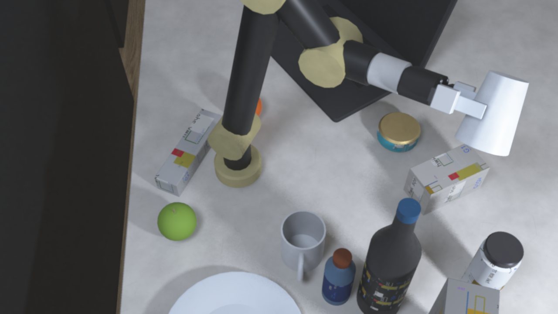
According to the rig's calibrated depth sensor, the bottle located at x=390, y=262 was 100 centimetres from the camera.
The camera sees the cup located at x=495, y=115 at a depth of 88 centimetres.
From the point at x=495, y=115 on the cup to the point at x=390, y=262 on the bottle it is 30 centimetres.
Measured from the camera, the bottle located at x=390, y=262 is 100 centimetres away.
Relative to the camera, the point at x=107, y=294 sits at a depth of 209 centimetres.
